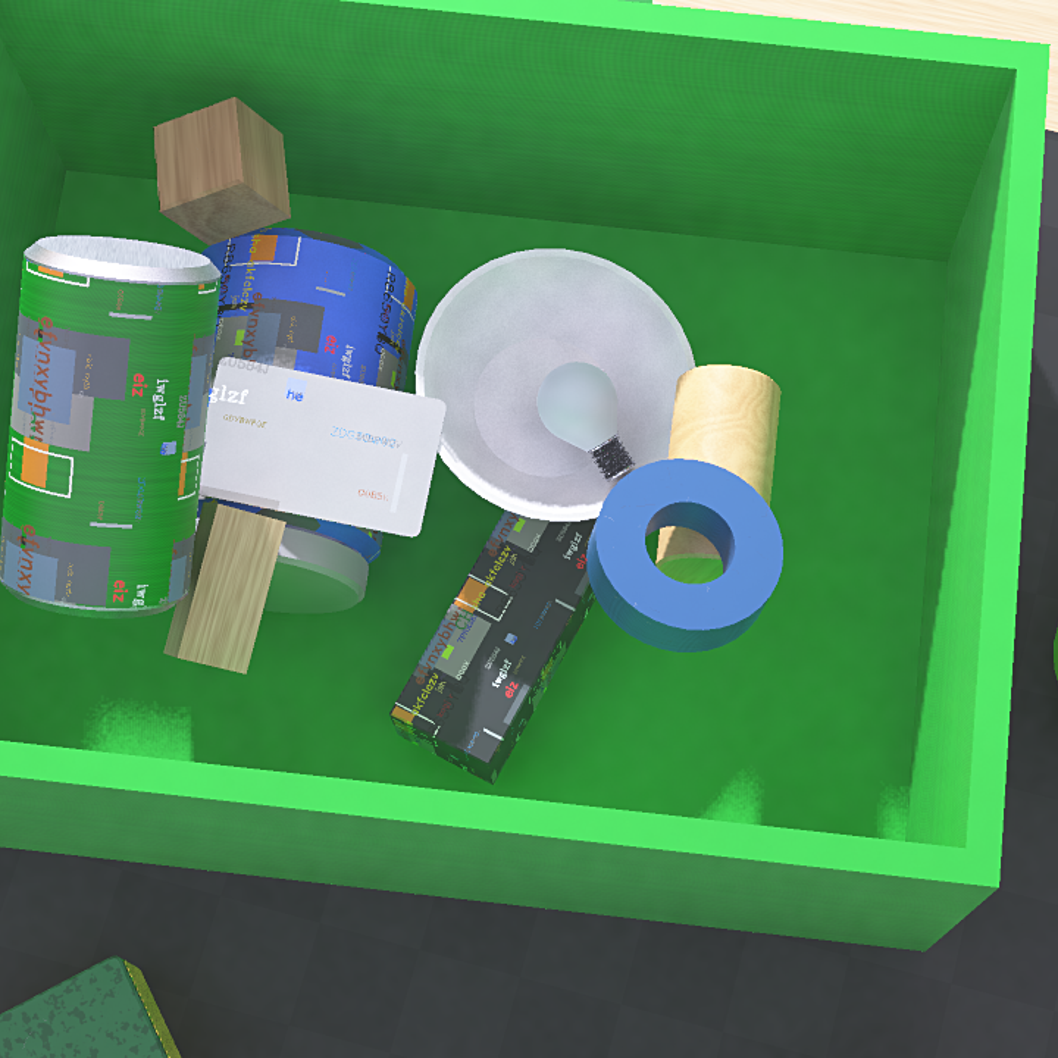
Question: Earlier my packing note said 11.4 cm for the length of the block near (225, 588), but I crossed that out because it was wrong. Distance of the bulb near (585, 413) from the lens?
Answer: 85.7 cm

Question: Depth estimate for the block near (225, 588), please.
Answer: 81.2 cm

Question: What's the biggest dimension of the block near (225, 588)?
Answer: 5.6 cm

